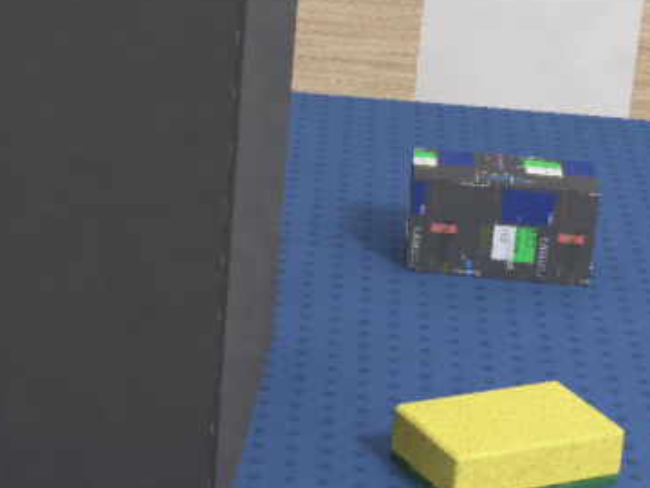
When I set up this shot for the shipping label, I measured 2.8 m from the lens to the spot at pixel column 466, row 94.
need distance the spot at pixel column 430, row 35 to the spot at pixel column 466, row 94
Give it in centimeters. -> 9.1 centimetres
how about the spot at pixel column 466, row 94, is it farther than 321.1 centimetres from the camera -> No
